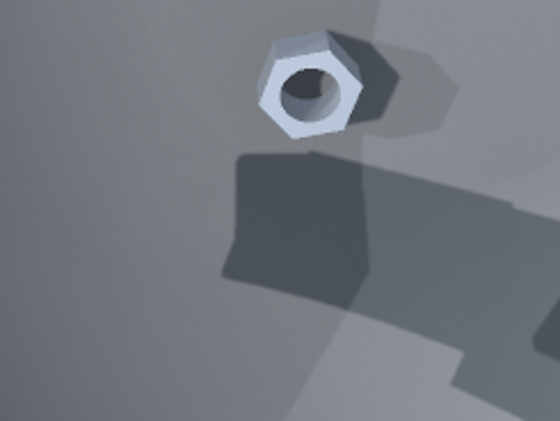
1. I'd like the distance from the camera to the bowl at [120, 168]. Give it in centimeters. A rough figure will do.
Depth: 17 centimetres.
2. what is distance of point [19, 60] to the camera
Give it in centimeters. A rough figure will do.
Close to 16 centimetres.
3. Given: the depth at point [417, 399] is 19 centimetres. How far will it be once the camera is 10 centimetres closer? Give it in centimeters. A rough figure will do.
That would be 9 centimetres.
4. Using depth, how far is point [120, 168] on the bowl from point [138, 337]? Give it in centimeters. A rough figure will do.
Straight line: 3 centimetres.
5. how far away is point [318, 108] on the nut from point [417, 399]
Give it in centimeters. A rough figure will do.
5 centimetres
